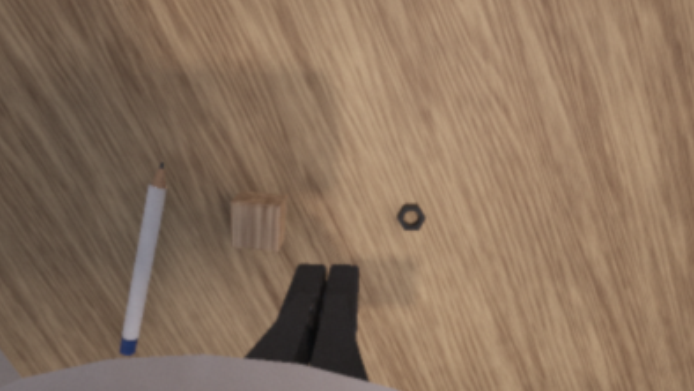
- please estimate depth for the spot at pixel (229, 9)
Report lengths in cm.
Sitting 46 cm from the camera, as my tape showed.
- 46 cm, going by the figure you gave.
